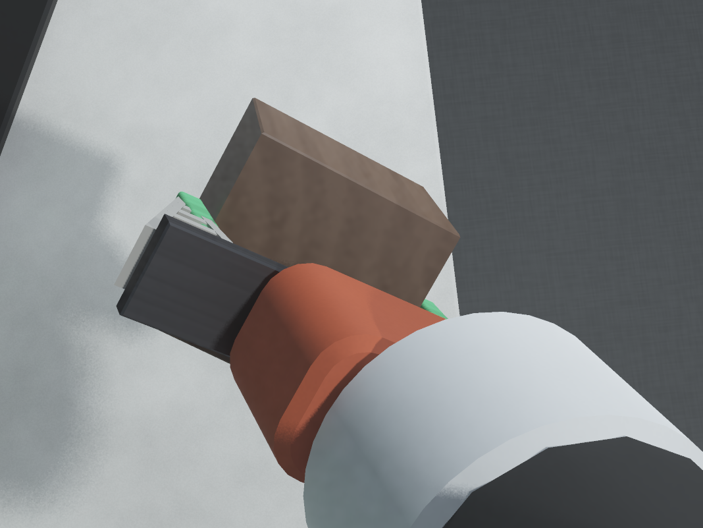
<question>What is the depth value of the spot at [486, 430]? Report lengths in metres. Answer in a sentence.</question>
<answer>Seen from the camera, the spot at [486, 430] lies at a depth of 0.219 m.</answer>
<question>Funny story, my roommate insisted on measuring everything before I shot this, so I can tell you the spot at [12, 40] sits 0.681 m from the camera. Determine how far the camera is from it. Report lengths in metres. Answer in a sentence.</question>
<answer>The depth of the spot at [12, 40] is 0.681 m.</answer>
